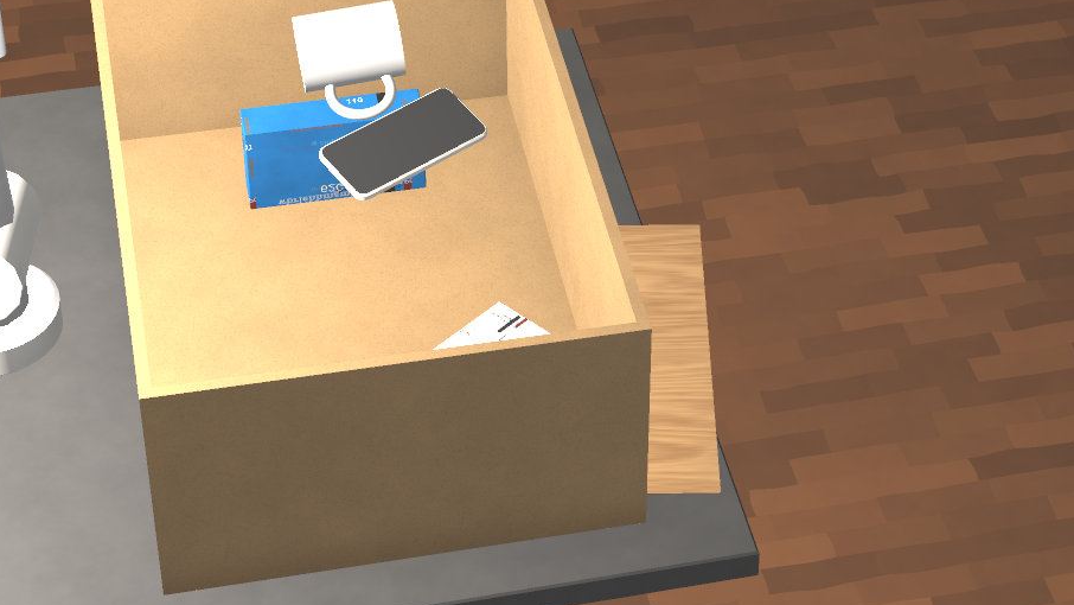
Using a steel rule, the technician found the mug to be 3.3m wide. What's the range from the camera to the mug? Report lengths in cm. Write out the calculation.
3.3m can't be right, so I'll go by the picture.
Physical size ≈ 9.4 cm
Endpoints: (302, 72), (403, 55)
Apparent size = √((403 − 302)² + (72 − 55)²) = 102 px
Focal length ≈ 2860 px
Depth = focal length × physical size ÷ apparent size = 2860 × 9.4 ÷ 102 = 263.6 cm
